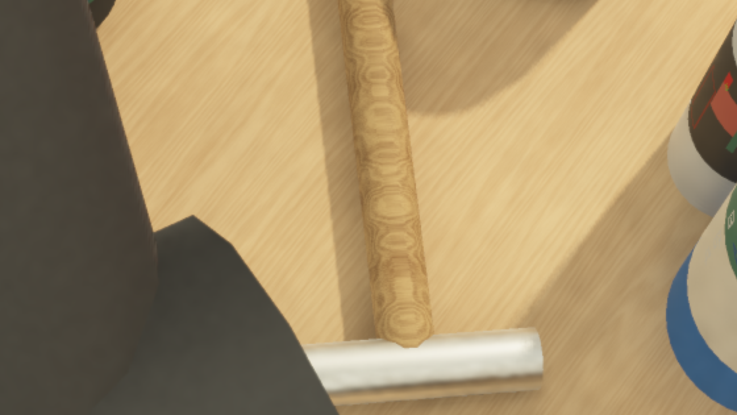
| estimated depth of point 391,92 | 92.5 cm |
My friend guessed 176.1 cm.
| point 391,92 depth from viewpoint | 92.5 cm |
